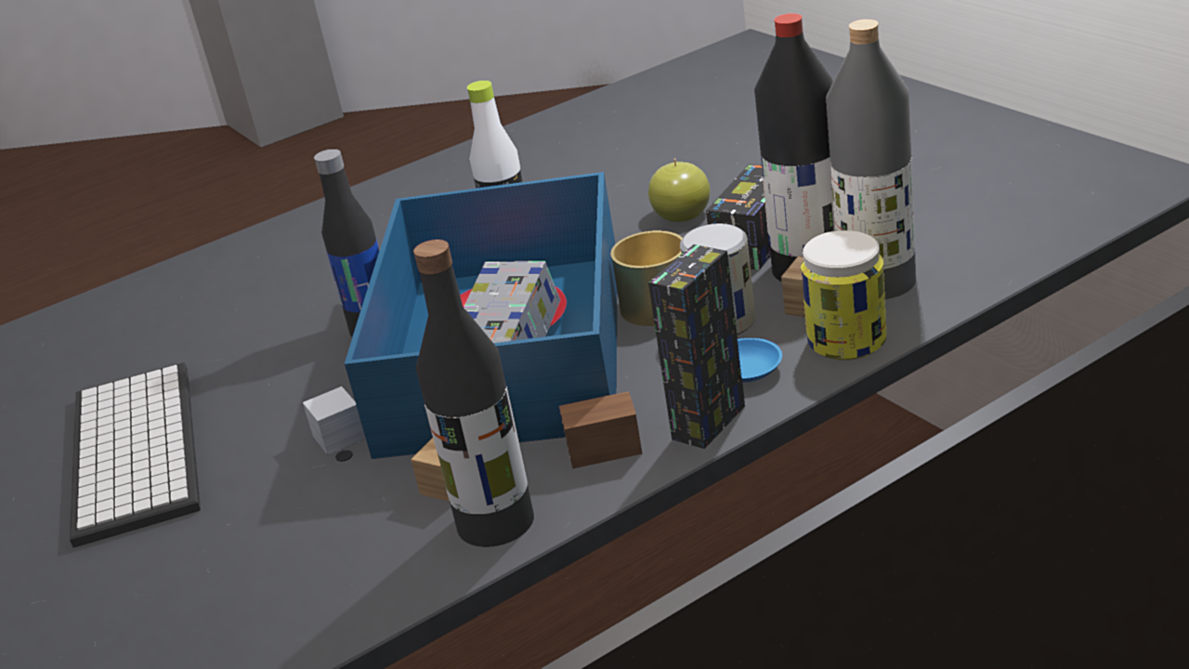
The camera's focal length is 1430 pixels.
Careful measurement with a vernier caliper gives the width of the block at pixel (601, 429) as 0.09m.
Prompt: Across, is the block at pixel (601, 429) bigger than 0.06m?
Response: Yes.

